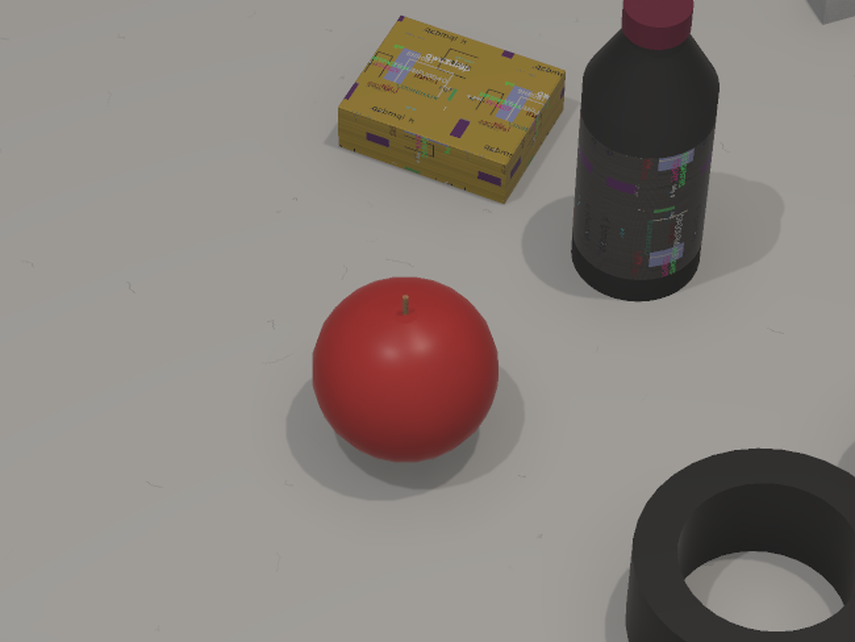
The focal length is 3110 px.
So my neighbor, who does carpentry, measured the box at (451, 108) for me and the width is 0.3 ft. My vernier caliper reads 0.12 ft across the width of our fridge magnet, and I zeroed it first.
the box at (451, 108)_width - 0.3 ft.
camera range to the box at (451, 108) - 4.7 ft.
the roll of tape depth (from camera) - 4.3 ft.
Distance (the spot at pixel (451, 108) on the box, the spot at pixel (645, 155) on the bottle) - 0.5 ft.
